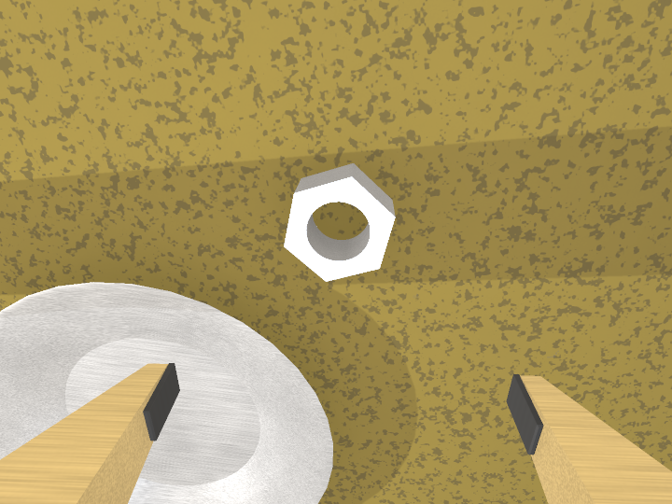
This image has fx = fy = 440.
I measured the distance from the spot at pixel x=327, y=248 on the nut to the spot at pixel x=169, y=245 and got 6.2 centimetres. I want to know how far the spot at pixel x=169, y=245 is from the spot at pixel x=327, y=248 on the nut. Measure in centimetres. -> Using the given value, 6.2 centimetres.
